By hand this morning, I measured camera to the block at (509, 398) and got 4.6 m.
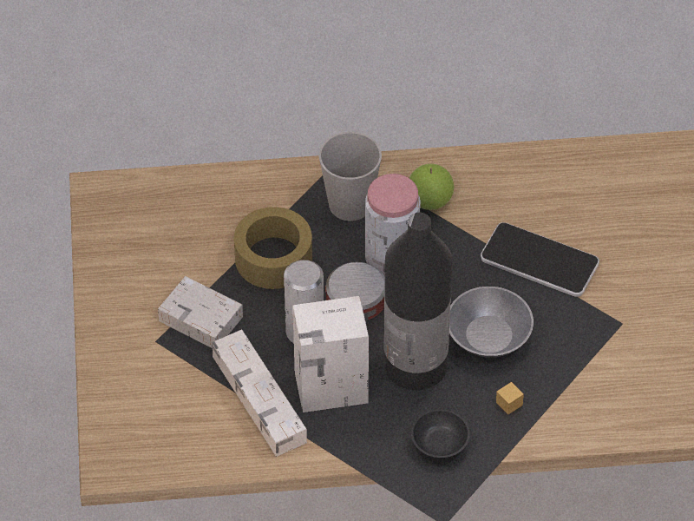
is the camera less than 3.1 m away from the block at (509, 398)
no
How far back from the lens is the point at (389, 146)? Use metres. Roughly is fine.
6 m
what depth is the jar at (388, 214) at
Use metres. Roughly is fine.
4.7 m
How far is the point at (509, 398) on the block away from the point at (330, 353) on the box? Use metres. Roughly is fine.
0.3 m
